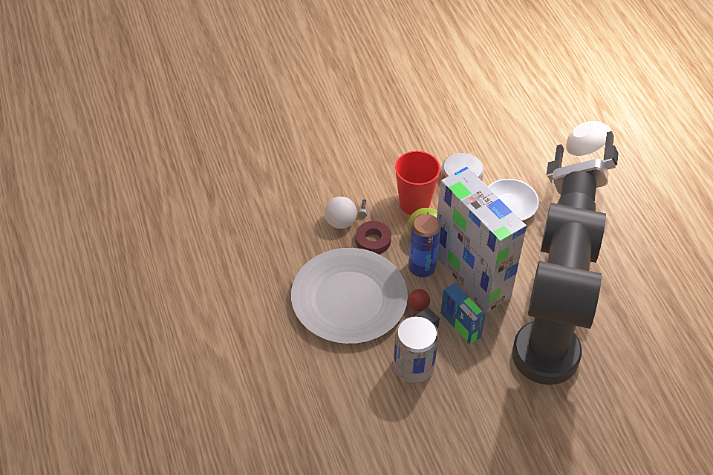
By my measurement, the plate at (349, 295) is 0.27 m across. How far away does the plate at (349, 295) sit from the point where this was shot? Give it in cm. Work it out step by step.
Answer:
Real size = 27.0 cm (given)
Edges: (291, 295), (407, 295)
Size in pixels = 407 - 291 = 116 px
Focal length ~ 1100 px
Distance from the camera = focal length * real size / size in pixels = 1100 * 27.0 / 116 = 256.0 cm
